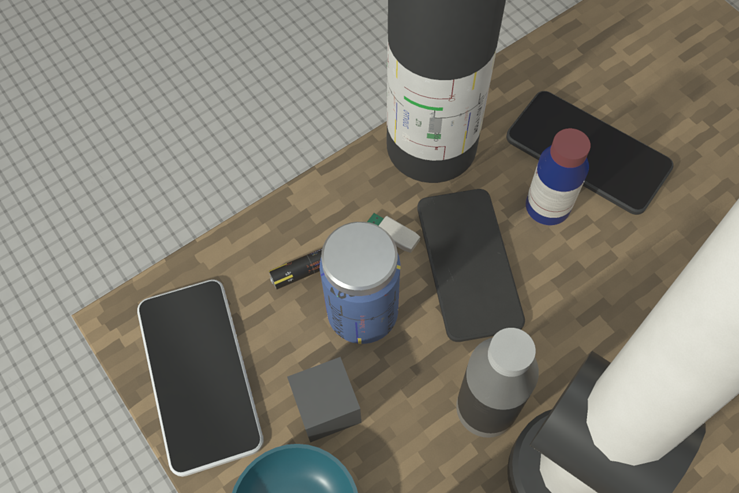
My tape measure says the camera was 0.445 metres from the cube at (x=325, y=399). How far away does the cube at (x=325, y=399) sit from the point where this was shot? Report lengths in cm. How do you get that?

Depth ≈ 44.5 cm (from the question)
No estimate is needed, so the answer is 44.5 cm.
